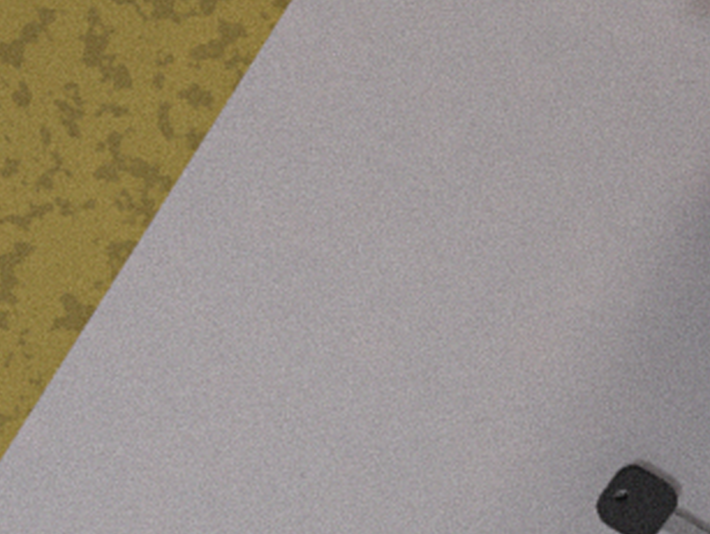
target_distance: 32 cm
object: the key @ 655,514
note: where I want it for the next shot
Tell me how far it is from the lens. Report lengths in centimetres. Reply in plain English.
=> I'd estimate 25.5 cm.
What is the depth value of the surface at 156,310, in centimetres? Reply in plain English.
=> The depth is 25.8 cm.
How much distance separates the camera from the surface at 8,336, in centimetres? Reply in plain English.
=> Maybe 26.3 cm.
